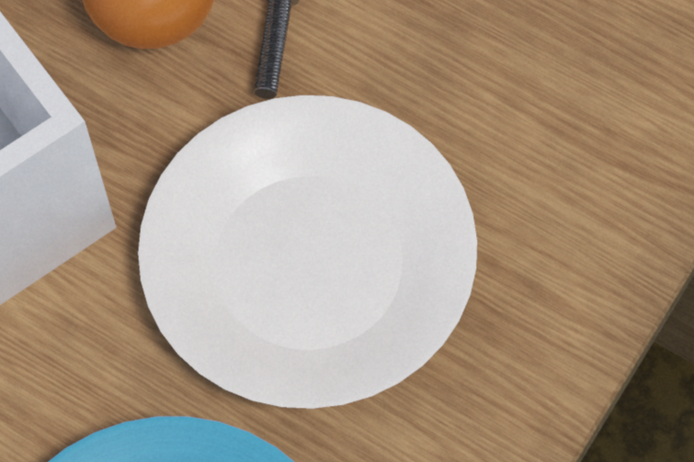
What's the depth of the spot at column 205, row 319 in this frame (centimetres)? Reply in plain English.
Around 100.4 centimeters.

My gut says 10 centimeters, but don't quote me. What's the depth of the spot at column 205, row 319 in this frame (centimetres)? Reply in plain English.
About 100.4 centimeters.

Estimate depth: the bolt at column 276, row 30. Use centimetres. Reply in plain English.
Somewhere near 106 centimeters.

